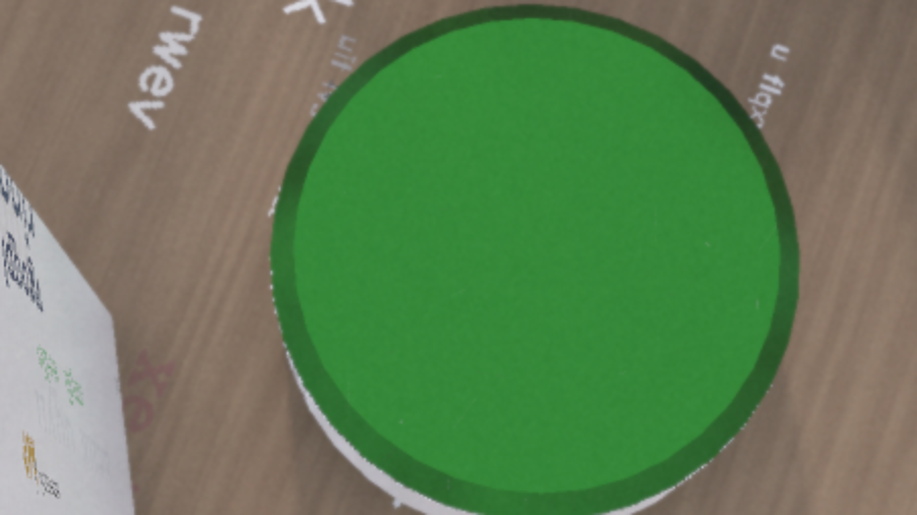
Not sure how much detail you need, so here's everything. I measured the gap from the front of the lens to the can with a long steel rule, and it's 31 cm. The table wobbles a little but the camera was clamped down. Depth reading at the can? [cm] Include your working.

Depth = 31.0 cm (given)
Answer: 31.0 cm
